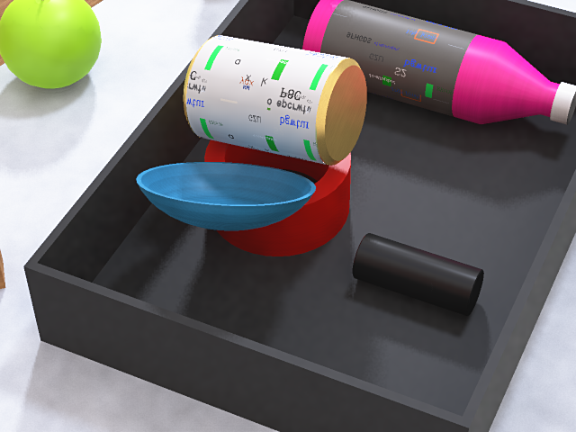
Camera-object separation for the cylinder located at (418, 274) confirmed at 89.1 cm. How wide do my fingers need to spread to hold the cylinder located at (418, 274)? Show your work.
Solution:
Distance = 89.1 cm (your figure)
Edges: (410, 296), (425, 251)
Size in pixels = √((425 - 410)² + (296 - 251)²) = 47 px
Focal length ≈ 1330 px
Real size = distance × size in pixels / focal length = 89.1 × 47 / 1330 = 3.1 cm
